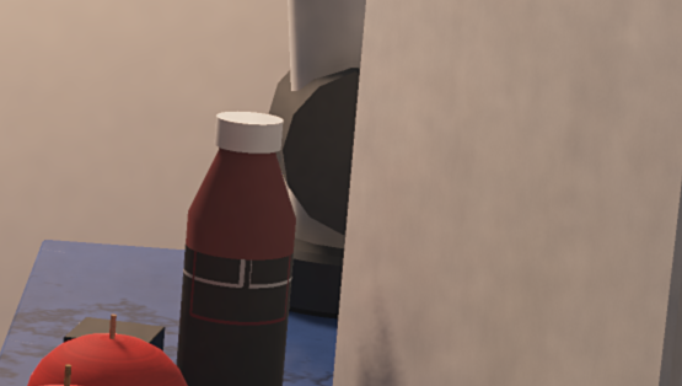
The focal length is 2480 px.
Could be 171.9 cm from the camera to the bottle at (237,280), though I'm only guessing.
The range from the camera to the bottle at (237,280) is 110.7 cm.
